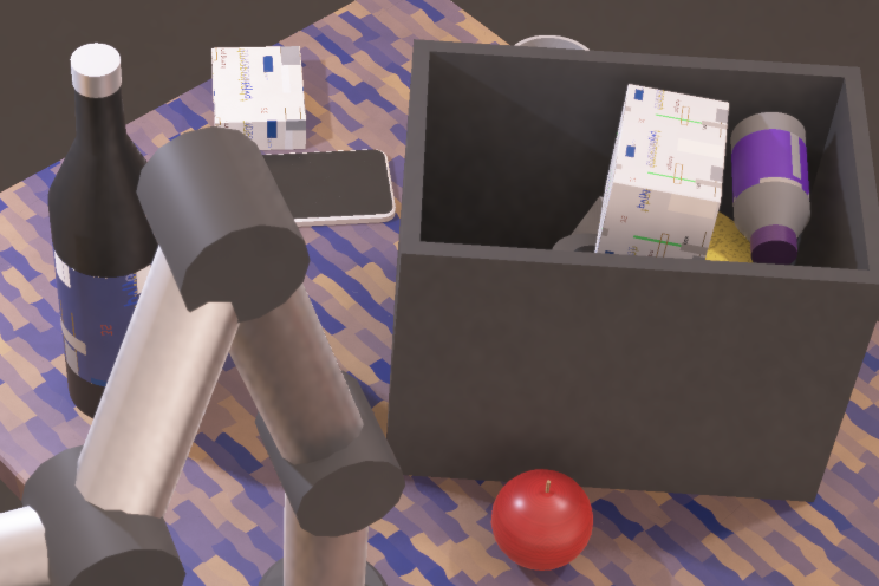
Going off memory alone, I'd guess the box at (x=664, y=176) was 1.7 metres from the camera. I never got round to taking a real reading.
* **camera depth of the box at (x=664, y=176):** 1.32 metres
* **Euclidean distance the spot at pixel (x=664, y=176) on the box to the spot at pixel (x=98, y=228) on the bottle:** 0.36 metres
